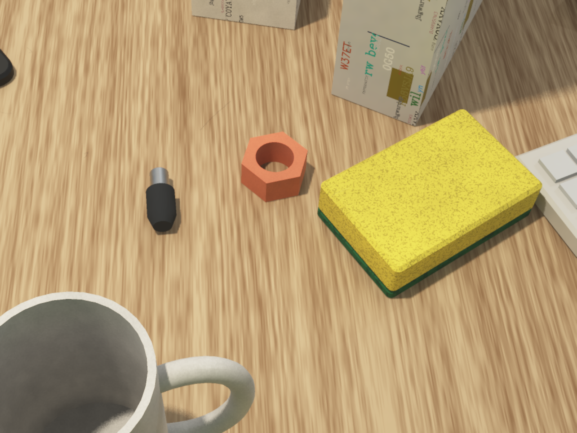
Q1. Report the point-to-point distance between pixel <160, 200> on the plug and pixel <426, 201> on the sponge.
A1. About 136 millimetres

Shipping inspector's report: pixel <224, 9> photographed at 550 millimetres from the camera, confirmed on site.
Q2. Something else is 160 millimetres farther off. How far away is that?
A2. 710 millimetres

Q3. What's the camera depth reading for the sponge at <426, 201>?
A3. About 447 millimetres

